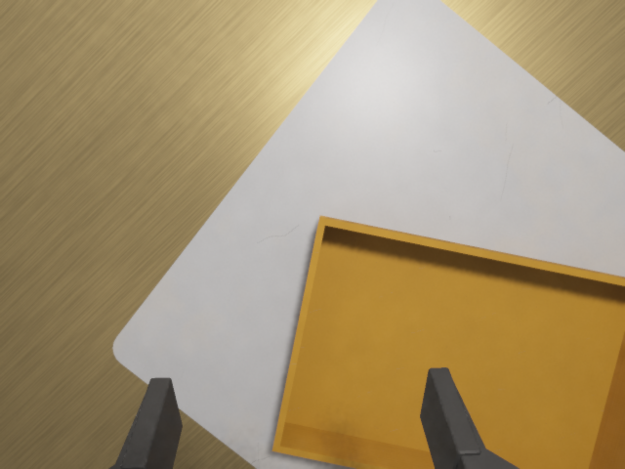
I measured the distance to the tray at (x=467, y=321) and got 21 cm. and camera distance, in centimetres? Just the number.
21
